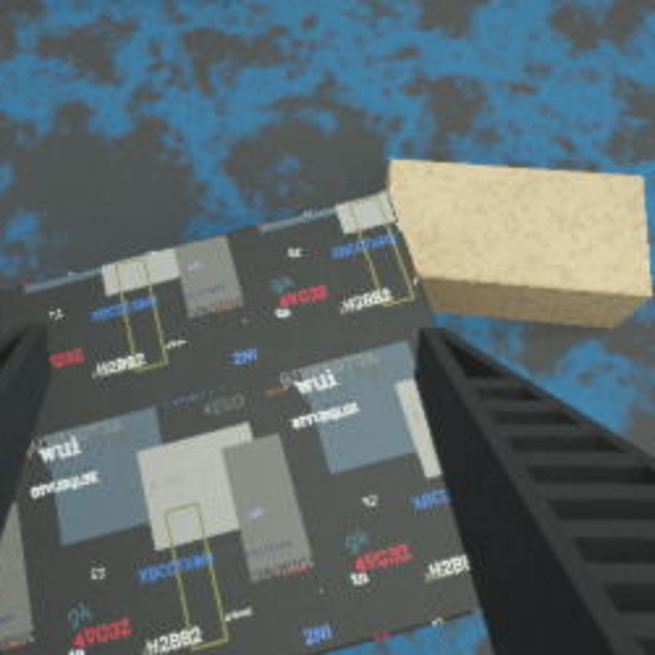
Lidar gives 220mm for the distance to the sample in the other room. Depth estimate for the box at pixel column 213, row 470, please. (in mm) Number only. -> 172
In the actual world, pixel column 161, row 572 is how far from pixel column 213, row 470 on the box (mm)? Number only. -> 24
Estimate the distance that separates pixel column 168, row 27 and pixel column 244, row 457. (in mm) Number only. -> 224
